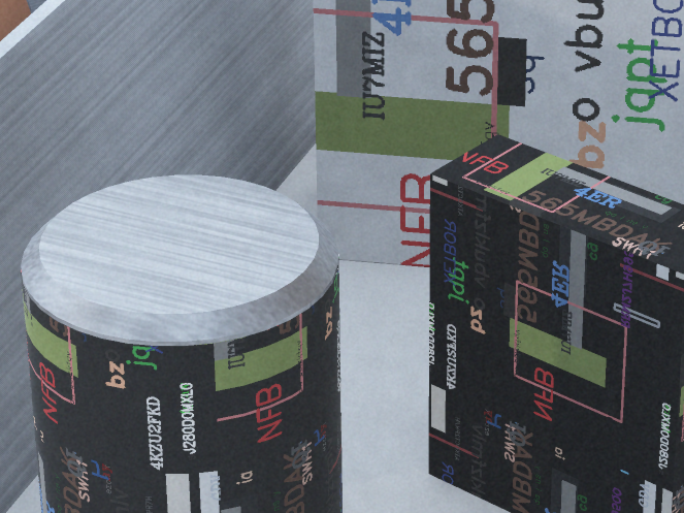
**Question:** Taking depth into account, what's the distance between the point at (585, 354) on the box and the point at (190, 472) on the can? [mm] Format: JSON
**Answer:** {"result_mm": 130}

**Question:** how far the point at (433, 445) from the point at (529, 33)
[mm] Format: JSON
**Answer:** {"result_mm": 126}

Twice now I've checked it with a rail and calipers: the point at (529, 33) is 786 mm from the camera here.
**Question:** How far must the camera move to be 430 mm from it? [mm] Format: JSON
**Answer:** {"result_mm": 356}

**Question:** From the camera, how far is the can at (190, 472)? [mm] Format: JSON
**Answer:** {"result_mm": 581}

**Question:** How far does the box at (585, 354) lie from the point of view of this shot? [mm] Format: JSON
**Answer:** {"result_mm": 677}

